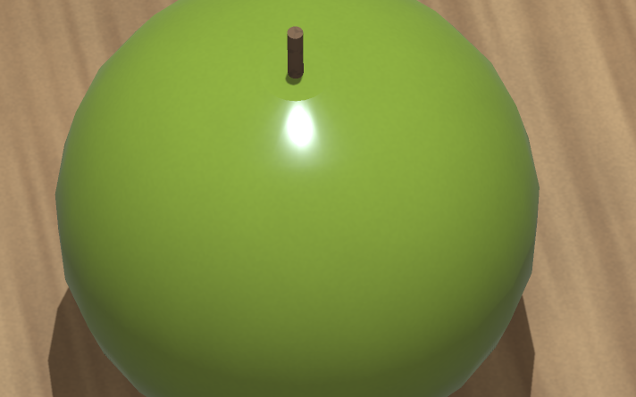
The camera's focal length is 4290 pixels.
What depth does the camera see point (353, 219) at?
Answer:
66.9 centimeters
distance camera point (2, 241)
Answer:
74.8 centimeters
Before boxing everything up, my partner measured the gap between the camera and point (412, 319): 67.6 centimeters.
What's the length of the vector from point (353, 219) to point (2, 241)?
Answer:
10 centimeters
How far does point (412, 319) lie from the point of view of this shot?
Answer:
67.6 centimeters
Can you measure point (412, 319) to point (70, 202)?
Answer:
6 centimeters
